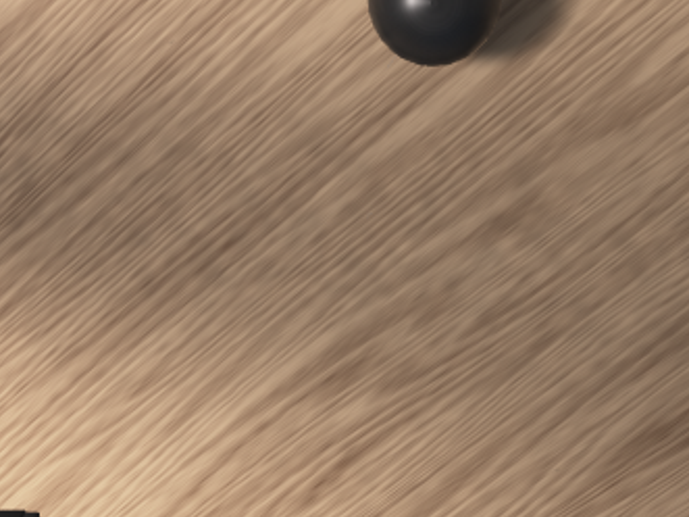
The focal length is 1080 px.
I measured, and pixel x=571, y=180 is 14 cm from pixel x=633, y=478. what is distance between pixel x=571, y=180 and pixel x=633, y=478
14 cm.
